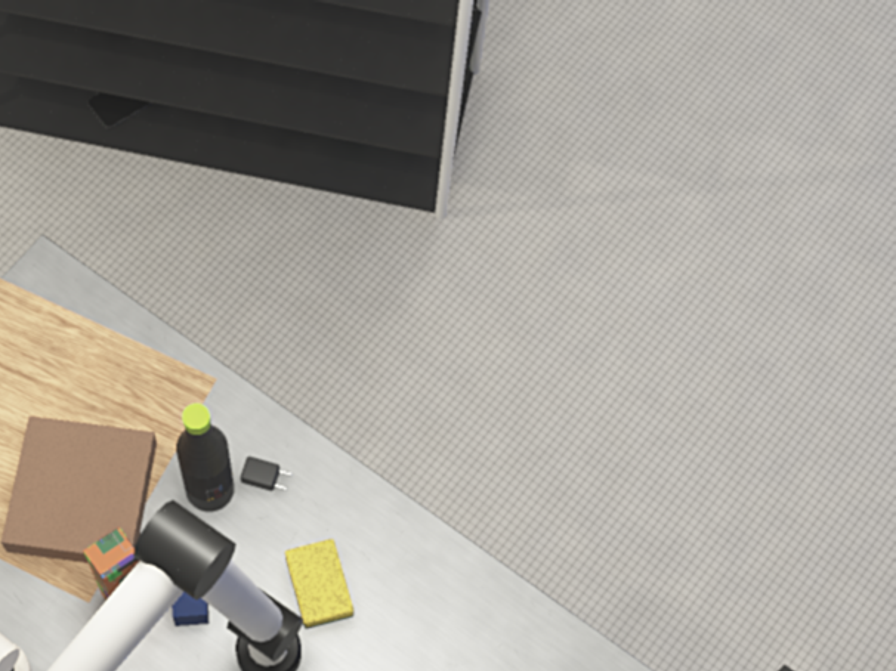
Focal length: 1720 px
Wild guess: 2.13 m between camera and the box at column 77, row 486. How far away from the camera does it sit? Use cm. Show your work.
True size ≈ 15.9 cm
Opposite edges: (15, 482), (146, 501)
Size in the image = √((146 - 15)² + (501 - 482)²) = 132 px
Distance from the camera = focal length · true size / size in the image = 1720 · 15.9 / 132 = 207.2 cm
